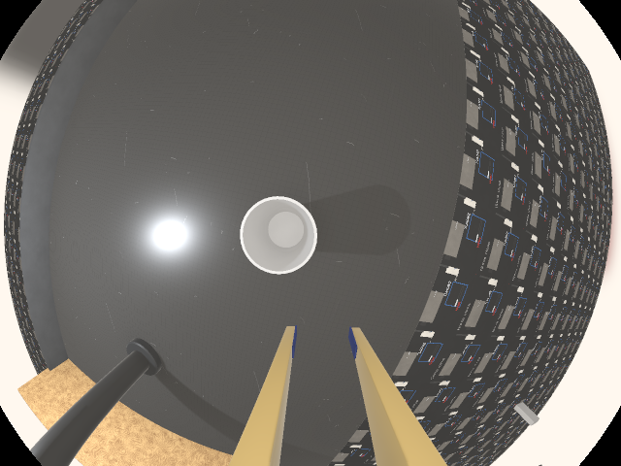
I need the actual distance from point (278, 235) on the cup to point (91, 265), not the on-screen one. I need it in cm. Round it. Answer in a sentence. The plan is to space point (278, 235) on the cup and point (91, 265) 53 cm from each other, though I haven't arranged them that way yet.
The distance is about 45 cm.
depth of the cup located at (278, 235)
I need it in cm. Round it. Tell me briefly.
31 cm, roughly.
